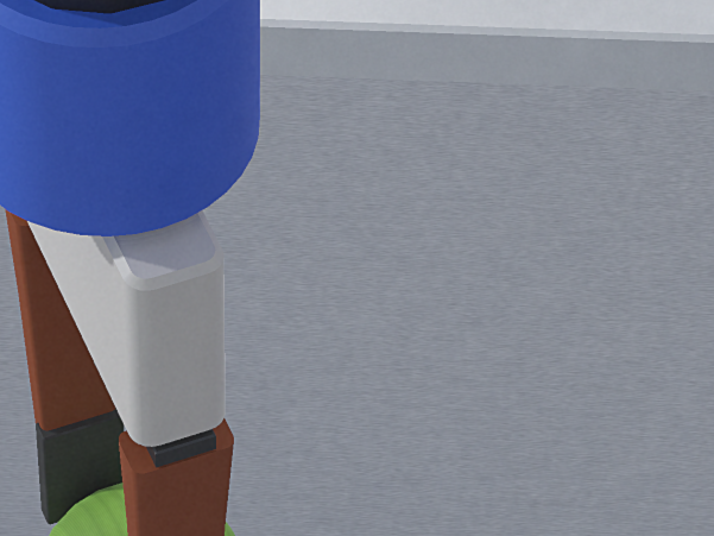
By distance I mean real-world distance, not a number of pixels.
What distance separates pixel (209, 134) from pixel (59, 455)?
Approx. 19.9 centimetres
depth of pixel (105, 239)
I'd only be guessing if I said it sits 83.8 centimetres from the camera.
Approx. 90.4 centimetres
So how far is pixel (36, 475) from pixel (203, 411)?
Approx. 150.1 centimetres
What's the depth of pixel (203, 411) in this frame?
Approx. 93.7 centimetres
